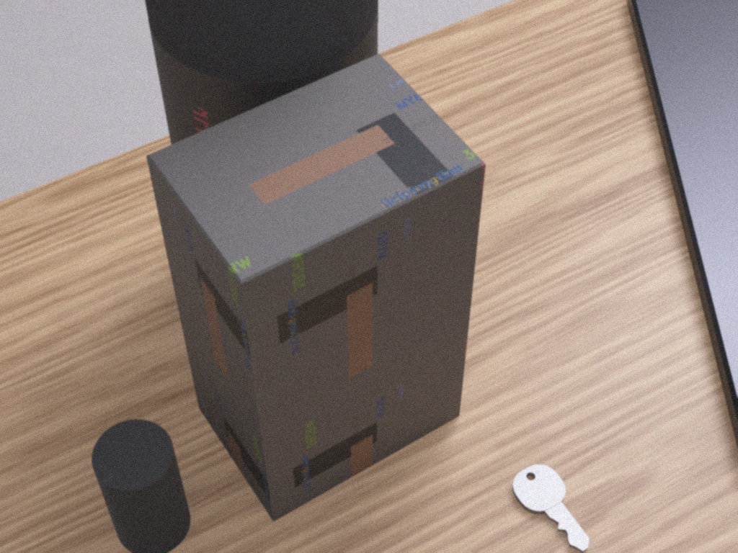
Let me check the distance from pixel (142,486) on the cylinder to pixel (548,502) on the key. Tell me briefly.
Around 16.8 centimetres.

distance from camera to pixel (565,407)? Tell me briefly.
54.3 centimetres, roughly.

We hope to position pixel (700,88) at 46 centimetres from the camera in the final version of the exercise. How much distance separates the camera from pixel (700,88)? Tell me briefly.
Somewhere near 65 centimetres.

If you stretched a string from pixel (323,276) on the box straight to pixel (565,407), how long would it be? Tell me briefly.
Somewhere around 18 centimetres.

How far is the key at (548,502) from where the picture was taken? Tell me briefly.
It's 51 centimetres away.

